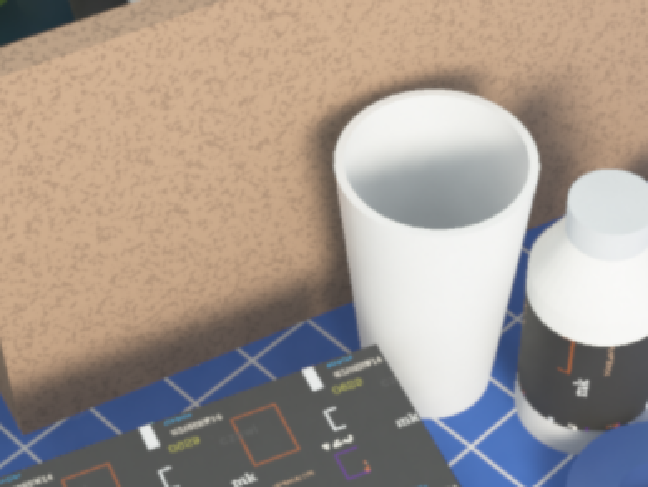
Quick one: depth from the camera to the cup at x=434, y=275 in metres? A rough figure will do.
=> 0.63 m
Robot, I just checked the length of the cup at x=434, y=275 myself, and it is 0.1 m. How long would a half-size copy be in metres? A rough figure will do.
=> 0.05 m
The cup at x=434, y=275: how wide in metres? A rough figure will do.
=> 0.06 m
